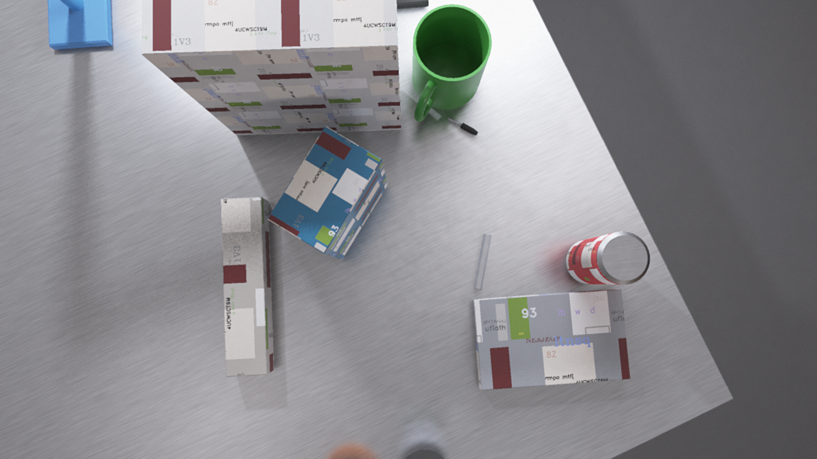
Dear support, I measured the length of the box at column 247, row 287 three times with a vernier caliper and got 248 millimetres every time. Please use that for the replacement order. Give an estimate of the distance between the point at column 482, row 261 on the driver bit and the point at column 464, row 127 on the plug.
203 millimetres
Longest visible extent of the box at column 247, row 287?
248 millimetres
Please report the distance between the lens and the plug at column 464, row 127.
970 millimetres
